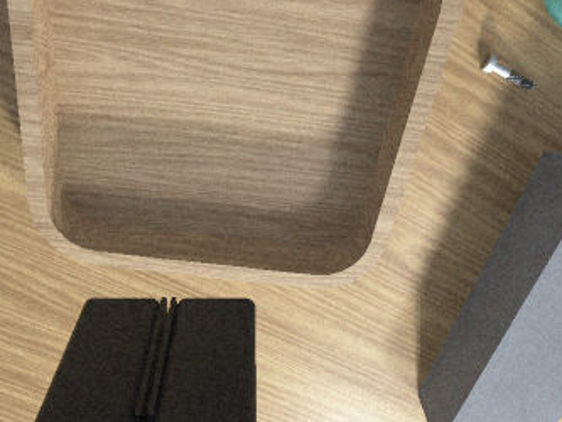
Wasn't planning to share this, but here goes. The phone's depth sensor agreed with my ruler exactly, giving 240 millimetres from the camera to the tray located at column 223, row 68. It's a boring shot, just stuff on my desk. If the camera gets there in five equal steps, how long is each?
That comes to 48 millimetres.
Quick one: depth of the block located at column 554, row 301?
It's 258 millimetres away.
